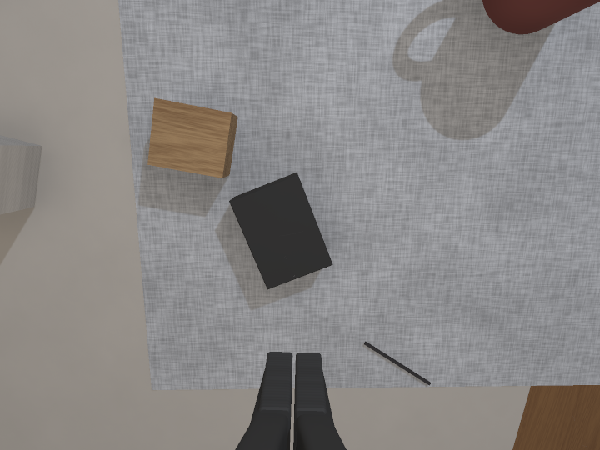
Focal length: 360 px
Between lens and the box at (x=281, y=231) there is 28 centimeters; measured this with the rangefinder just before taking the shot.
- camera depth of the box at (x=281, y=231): 28 centimeters
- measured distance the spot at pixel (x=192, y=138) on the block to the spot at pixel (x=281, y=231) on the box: 9 centimeters
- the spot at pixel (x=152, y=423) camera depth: 34 centimeters
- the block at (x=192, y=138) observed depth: 26 centimeters
